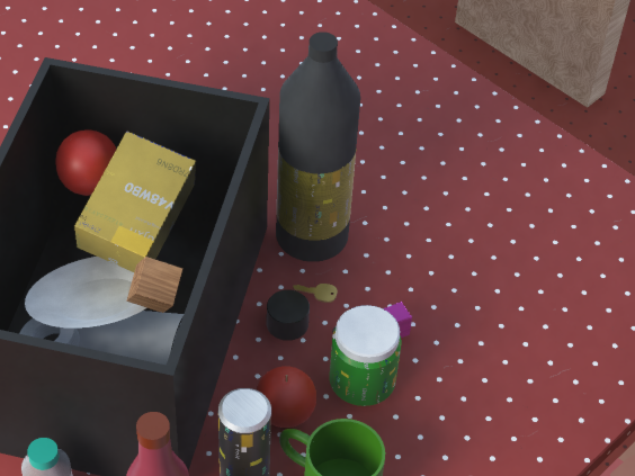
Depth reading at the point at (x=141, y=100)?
162 cm
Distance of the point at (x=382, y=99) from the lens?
191 cm
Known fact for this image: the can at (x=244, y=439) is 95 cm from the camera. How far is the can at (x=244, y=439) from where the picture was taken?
95 cm
